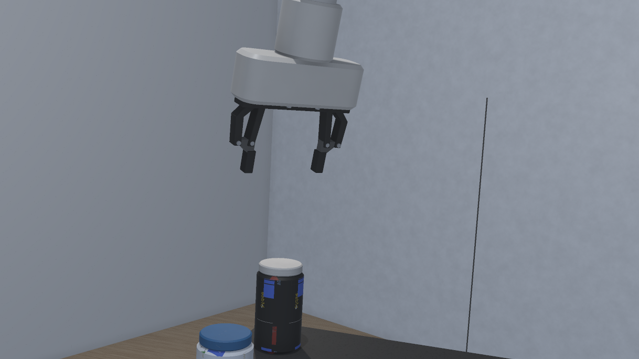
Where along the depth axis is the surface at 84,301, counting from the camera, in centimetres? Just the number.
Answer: 336.2
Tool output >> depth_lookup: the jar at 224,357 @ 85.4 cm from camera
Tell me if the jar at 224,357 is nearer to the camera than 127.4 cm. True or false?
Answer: True
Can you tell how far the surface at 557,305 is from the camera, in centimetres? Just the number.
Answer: 316.7
